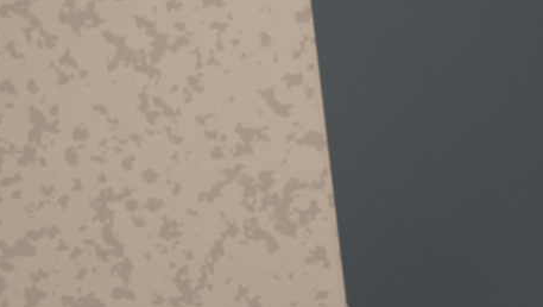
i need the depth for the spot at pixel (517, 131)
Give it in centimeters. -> That's 12 centimeters.
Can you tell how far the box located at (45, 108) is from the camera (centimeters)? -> Its depth is about 6.7 centimeters.
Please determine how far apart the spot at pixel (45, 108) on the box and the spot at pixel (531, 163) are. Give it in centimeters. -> approx 9.5 centimeters
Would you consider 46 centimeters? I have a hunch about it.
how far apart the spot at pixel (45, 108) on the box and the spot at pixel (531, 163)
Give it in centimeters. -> I get 9.5 centimeters.
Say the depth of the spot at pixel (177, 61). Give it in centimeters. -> Roughly 6.6 centimeters.
